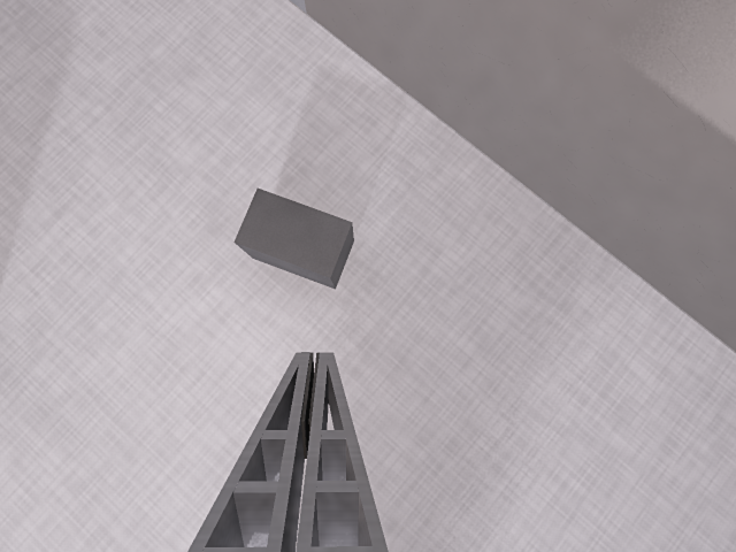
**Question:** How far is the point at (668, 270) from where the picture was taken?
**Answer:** ~23.8 inches

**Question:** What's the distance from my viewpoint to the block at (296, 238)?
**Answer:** ~9.7 inches

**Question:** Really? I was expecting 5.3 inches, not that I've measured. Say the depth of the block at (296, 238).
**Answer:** ~9.7 inches

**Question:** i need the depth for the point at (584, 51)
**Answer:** ~16.8 inches

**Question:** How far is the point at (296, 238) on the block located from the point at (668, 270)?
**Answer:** ~21.8 inches

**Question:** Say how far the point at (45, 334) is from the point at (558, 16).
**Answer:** ~18.3 inches

